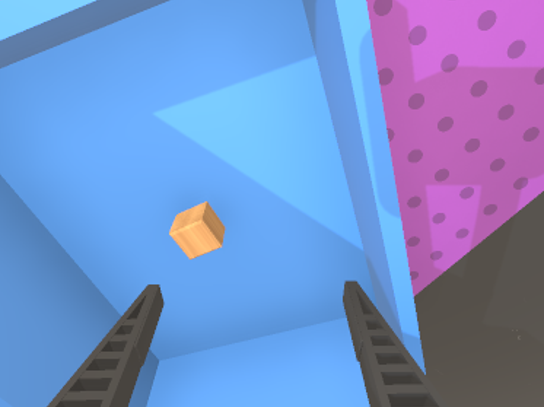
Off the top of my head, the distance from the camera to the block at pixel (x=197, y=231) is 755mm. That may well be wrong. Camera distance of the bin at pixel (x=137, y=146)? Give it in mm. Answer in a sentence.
Measured from the camera, the bin at pixel (x=137, y=146) is 150mm away.
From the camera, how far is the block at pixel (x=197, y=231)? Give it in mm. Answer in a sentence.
Along the camera's viewing axis, the block at pixel (x=197, y=231) is 153mm out.
